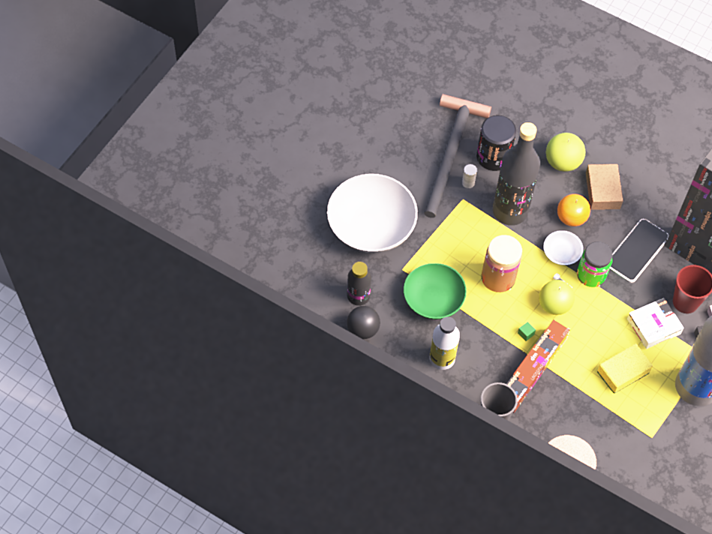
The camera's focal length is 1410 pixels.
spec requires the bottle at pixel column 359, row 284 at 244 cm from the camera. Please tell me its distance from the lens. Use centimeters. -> 279 cm.
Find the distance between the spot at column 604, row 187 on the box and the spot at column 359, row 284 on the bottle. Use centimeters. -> 59 cm.
